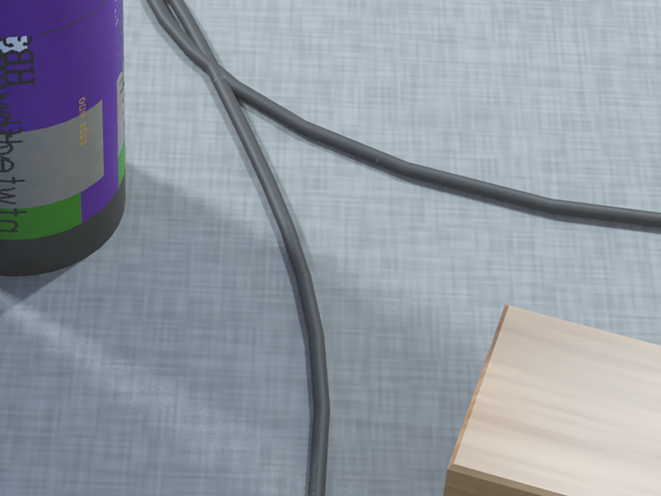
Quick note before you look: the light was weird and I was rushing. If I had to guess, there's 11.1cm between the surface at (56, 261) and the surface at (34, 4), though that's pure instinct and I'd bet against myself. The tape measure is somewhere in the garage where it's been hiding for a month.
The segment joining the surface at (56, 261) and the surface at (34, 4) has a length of 9.5cm.
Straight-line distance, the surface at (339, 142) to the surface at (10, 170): 11.3cm.
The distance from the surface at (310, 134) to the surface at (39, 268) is 9.5cm.
